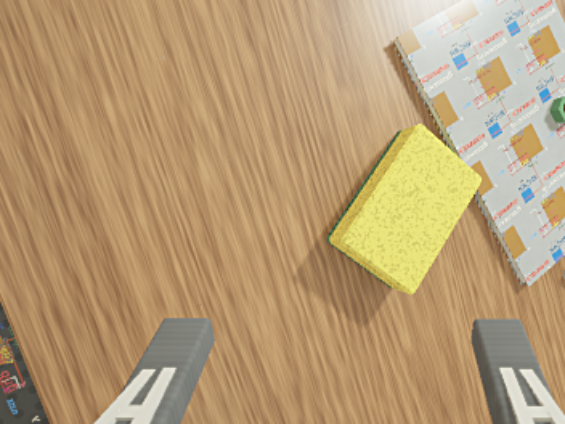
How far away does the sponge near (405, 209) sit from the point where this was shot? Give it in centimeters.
Approx. 30.6 cm.
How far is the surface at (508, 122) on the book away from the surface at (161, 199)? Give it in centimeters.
Approx. 25.3 cm.
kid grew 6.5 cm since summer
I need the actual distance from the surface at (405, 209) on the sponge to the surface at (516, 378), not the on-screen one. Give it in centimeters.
Approx. 22 cm.
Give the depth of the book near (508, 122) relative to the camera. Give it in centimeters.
Approx. 35 cm.
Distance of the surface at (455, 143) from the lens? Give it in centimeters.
Approx. 34 cm.
